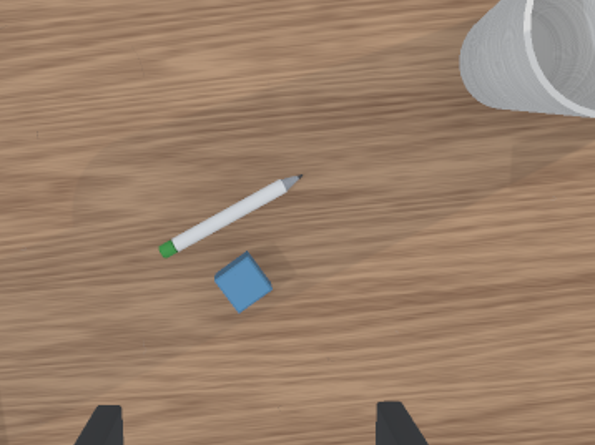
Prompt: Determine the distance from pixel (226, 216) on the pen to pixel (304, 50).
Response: Roughly 11.1 centimeters.

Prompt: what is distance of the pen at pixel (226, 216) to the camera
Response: 38.2 centimeters, roughly.

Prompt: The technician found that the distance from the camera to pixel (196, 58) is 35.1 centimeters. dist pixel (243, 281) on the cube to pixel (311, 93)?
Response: It comes to 11.3 centimeters.

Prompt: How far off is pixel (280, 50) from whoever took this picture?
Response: That's 35.5 centimeters.

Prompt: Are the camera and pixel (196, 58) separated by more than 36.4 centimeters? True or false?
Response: false

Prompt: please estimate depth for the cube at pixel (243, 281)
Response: The depth is 34.3 centimeters.

